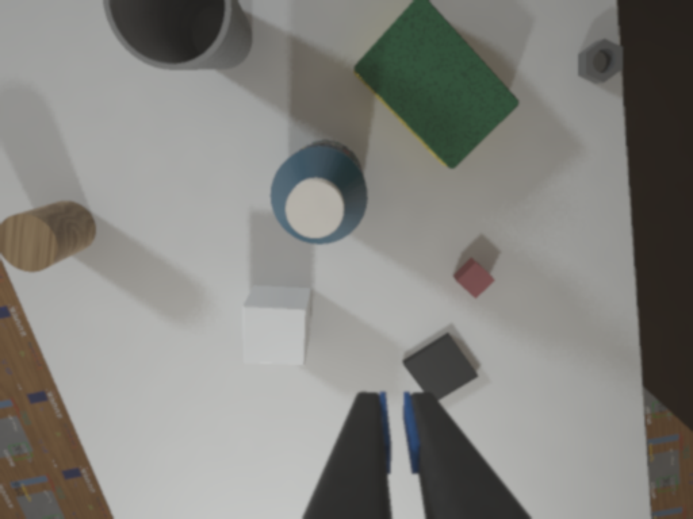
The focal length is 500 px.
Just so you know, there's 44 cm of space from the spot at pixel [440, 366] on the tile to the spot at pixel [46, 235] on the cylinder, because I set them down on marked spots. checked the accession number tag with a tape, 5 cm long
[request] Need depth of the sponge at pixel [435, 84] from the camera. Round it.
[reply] 47 cm.
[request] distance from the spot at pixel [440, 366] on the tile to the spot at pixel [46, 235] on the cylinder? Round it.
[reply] 44 cm.
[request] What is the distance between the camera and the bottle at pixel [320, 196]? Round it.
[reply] 35 cm.
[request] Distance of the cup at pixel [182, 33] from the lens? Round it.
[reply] 47 cm.
